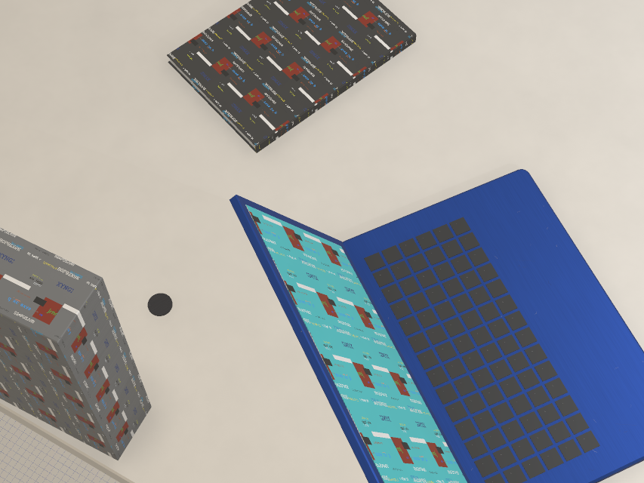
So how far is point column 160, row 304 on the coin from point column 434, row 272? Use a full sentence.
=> Measured in 3D, the distance from point column 160, row 304 on the coin to point column 434, row 272 is 10.6 inches.
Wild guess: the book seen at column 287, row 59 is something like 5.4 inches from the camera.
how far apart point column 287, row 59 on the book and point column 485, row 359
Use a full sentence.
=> Going straight from point column 287, row 59 on the book to point column 485, row 359 covers 15.7 inches.
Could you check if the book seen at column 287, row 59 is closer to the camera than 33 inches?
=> No
